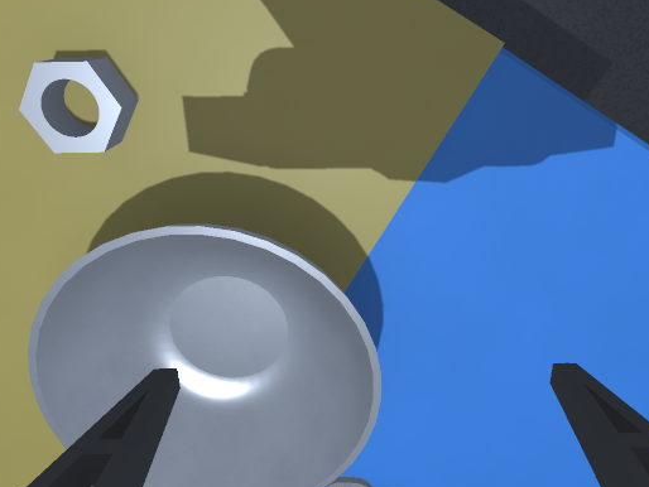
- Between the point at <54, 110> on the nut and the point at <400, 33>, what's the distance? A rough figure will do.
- 13 centimetres
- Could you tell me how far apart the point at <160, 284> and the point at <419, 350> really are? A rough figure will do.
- 12 centimetres
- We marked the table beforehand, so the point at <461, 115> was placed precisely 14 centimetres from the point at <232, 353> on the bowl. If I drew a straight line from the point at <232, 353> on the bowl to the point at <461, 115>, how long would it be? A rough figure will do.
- 14 centimetres
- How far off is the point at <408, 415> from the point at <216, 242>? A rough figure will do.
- 13 centimetres
